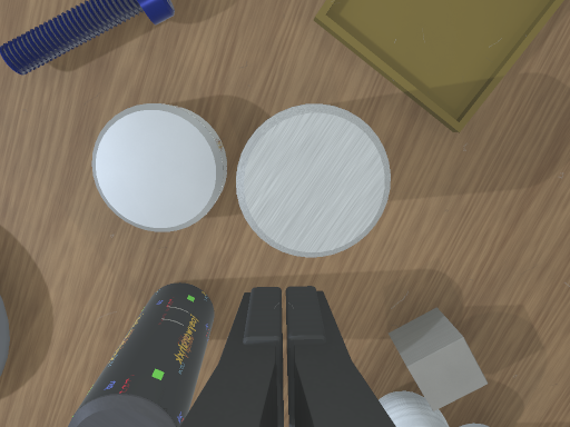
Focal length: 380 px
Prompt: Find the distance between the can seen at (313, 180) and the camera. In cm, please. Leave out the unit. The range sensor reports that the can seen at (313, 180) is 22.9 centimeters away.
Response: 22.9

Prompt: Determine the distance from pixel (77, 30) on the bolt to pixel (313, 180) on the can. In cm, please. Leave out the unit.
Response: 23

